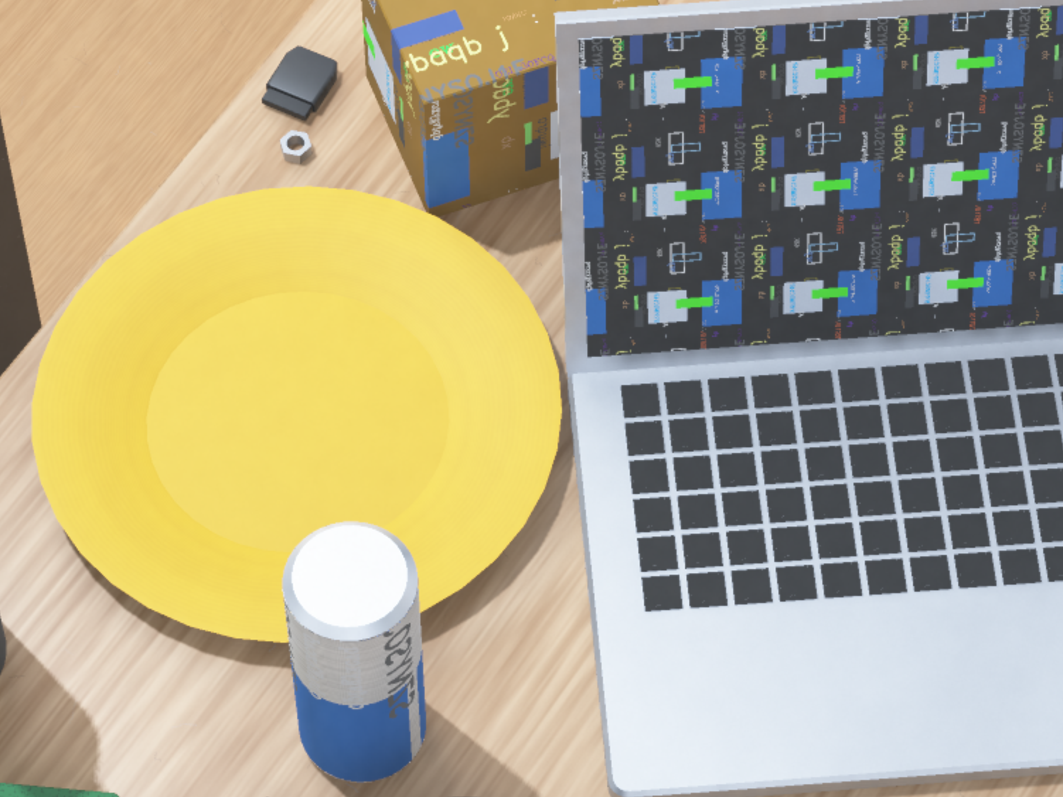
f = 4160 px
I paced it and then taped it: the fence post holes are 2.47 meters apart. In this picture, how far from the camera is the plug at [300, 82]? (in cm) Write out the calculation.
True size ≈ 2.6 cm
Edges: (274, 72), (325, 93)
Apparent size = √((325 - 274)² + (93 - 72)²) = 55 px
Distance from the camera = focal length × true size / apparent size = 4160 × 2.6 / 55 = 196.7 cm
